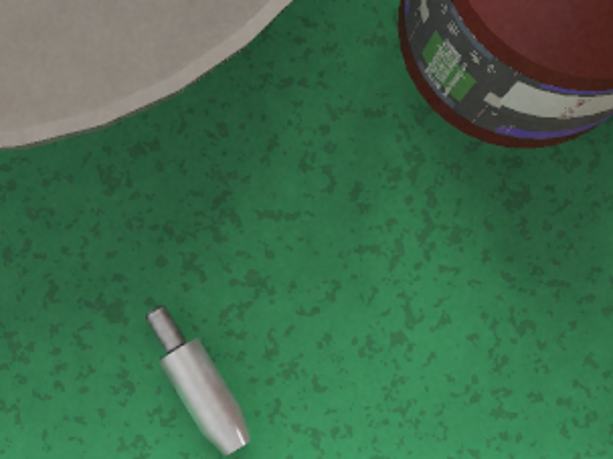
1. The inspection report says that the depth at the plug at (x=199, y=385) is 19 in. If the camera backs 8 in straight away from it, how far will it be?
27 in.
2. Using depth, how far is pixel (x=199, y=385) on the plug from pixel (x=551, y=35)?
5 in.
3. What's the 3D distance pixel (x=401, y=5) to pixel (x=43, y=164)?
4 in.
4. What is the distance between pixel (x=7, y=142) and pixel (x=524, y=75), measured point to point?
4 in.
